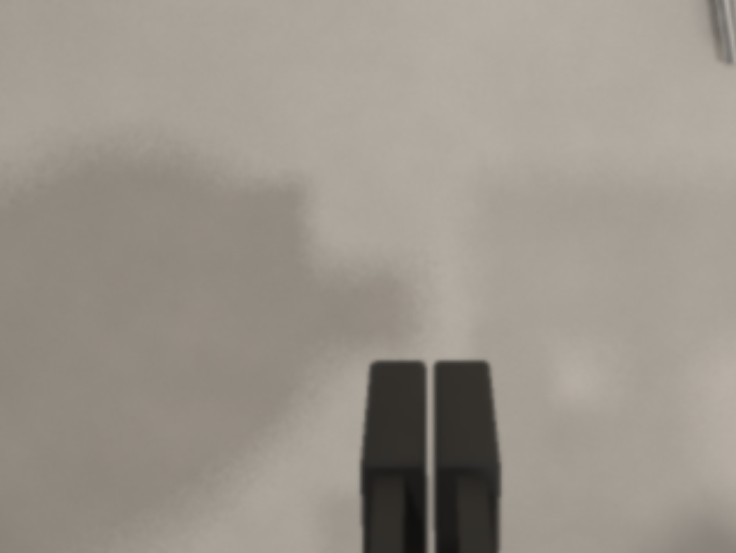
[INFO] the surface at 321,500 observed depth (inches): 11.5
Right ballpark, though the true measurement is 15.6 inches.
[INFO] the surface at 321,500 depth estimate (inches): 15.6
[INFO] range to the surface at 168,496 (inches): 15.6
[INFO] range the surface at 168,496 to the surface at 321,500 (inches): 2.1
